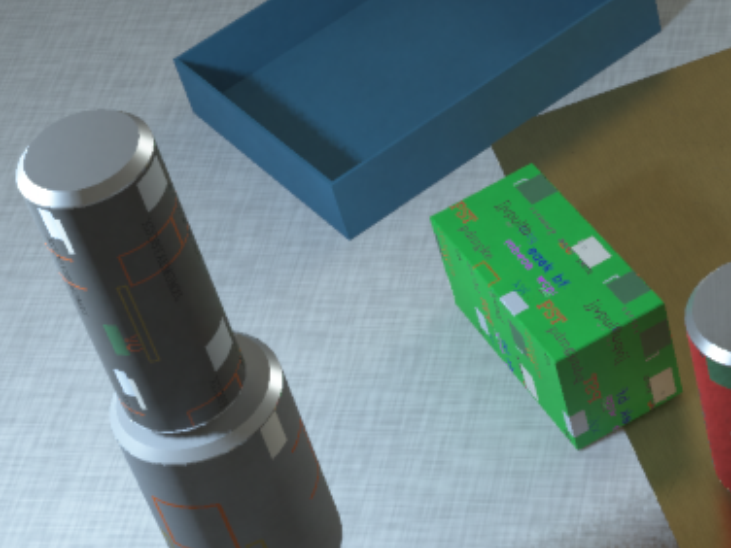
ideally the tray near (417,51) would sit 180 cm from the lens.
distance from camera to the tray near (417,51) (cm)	141.5
